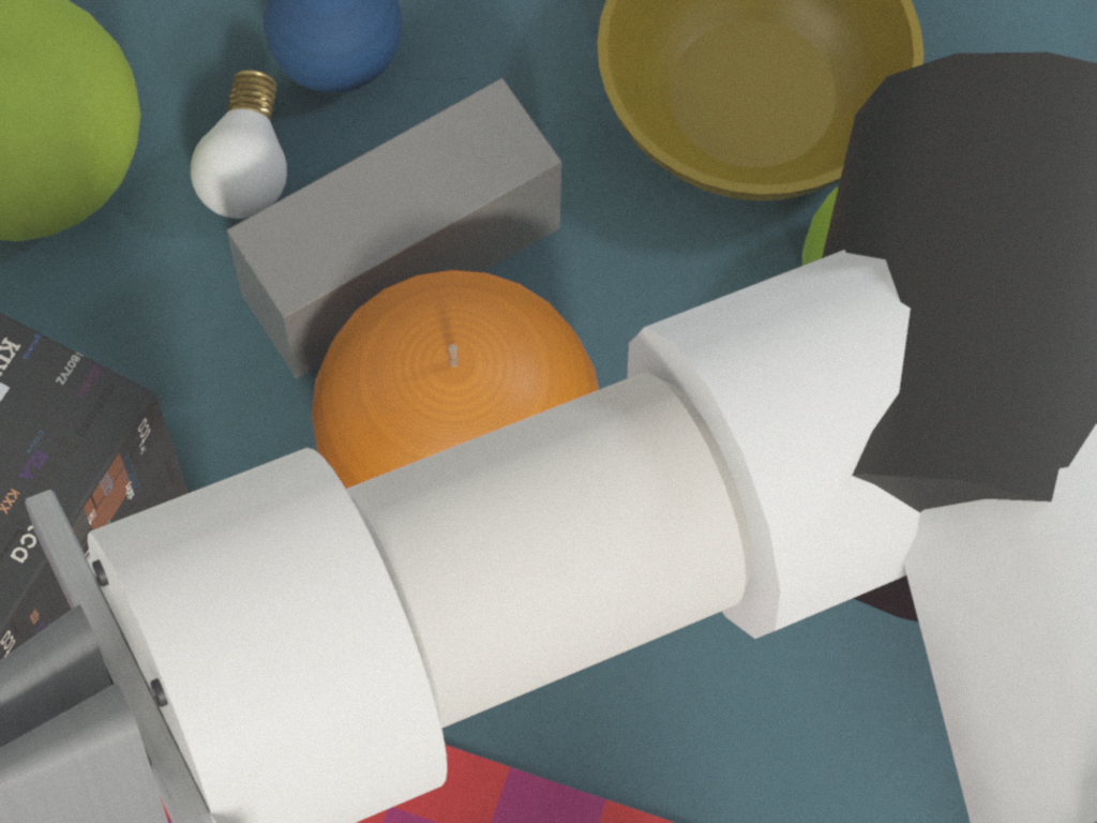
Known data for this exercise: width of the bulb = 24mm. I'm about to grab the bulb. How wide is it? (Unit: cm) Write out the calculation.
True size = 2.4 cm, as given
No estimate is needed, so the answer is 2.4 cm.
